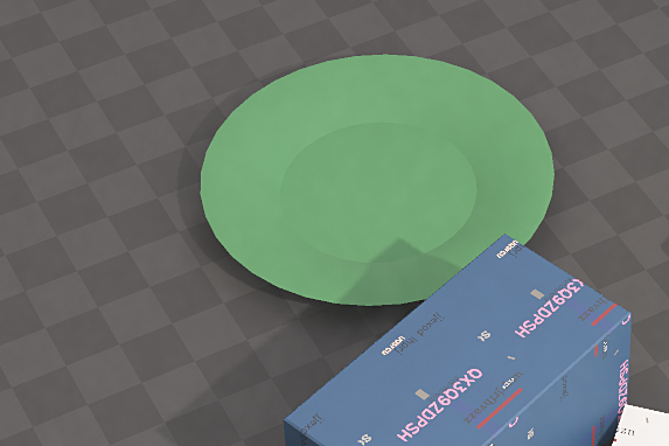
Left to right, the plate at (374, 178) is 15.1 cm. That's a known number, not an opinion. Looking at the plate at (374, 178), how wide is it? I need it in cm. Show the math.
True size = 15.1 cm (given)
No estimate is needed, so the answer is 15.1 cm.
